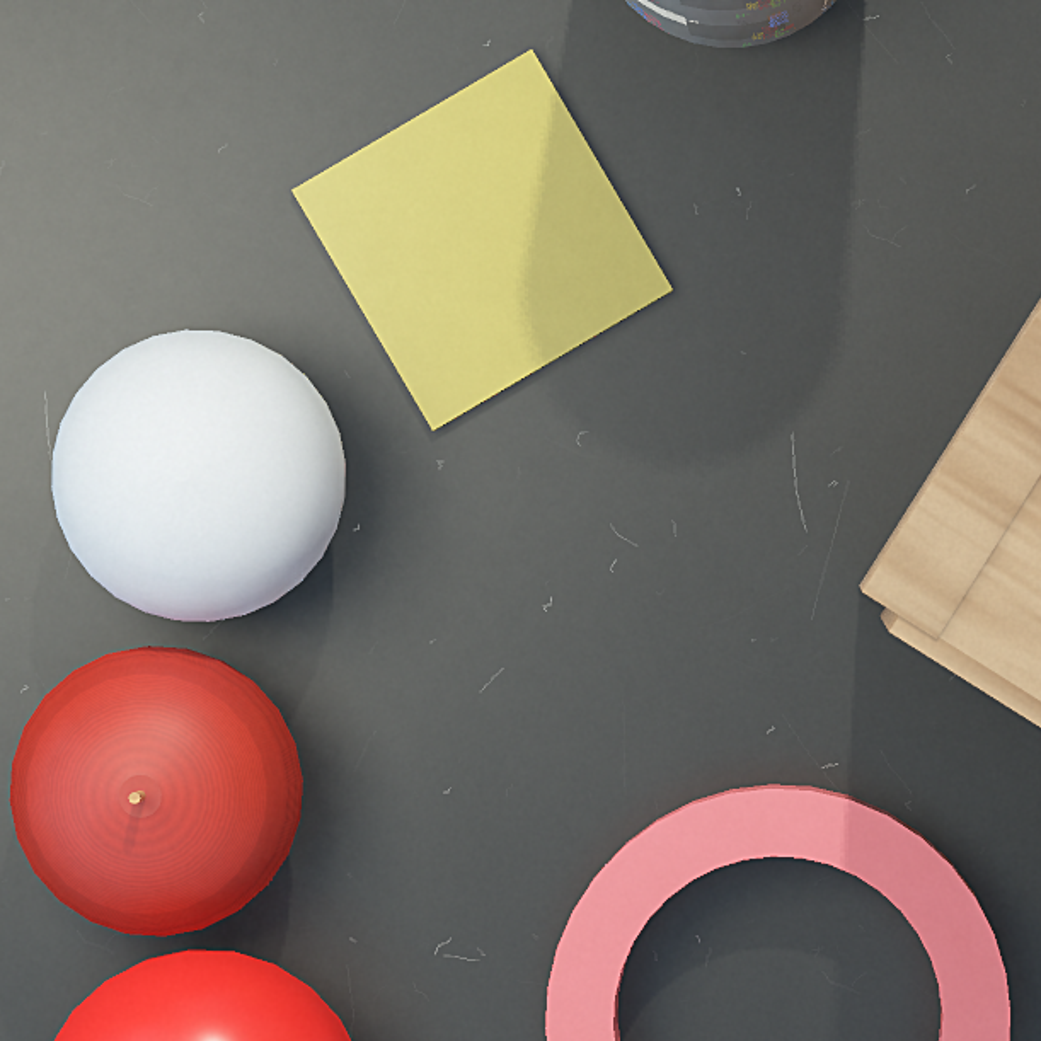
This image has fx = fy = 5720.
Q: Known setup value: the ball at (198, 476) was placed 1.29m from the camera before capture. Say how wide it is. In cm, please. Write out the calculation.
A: Depth = 129.0 cm, as given
Edge pixels: (51, 476), (345, 476)
Span in the image = 345 - 51 = 294 px
True span = depth * span in the image / focal length = 129.0 * 294 / 5720 = 6.6 cm
